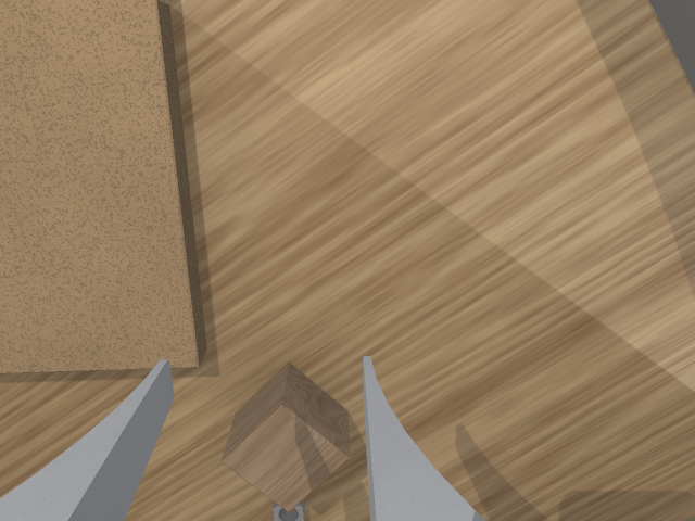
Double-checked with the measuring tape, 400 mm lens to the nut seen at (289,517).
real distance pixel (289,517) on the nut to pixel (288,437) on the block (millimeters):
106
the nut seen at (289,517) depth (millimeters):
400
